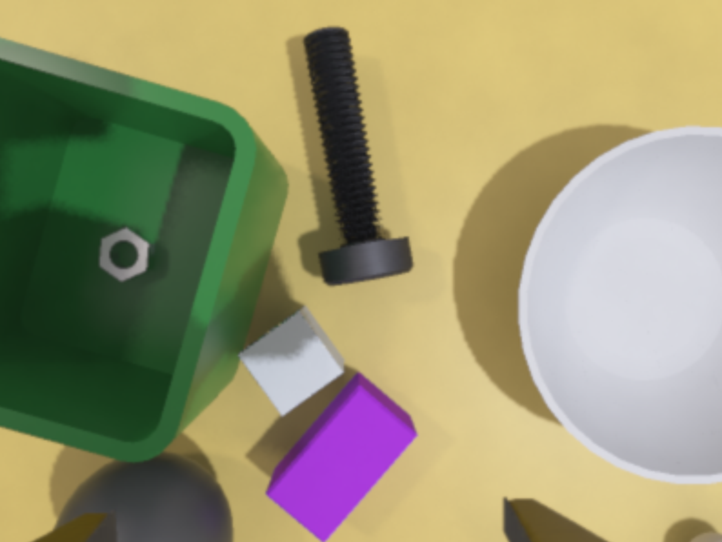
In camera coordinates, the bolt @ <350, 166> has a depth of 23 cm.
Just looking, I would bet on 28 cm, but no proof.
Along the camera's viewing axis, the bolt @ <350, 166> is 23 cm out.
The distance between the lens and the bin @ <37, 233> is 25 cm.
